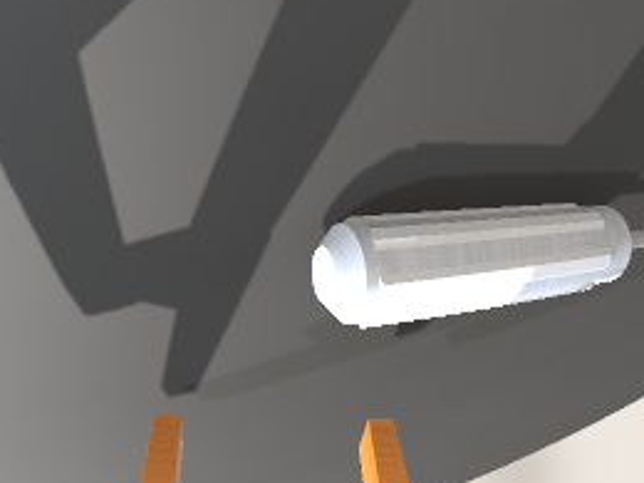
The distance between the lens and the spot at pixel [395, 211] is 9 cm.
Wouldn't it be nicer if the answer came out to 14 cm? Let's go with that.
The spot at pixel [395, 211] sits 9 cm from the camera.
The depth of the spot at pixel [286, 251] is 9 cm.
